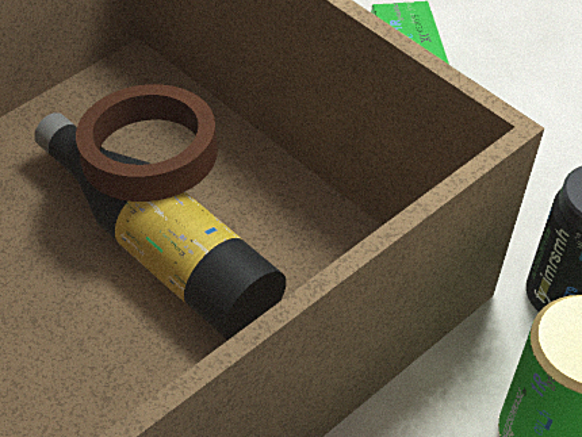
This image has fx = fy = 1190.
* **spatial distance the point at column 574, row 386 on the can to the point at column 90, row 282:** 35.5 cm
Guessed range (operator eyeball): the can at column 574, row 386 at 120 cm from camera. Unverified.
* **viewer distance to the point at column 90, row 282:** 85.9 cm
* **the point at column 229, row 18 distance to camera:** 91.7 cm
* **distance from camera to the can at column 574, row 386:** 69.6 cm
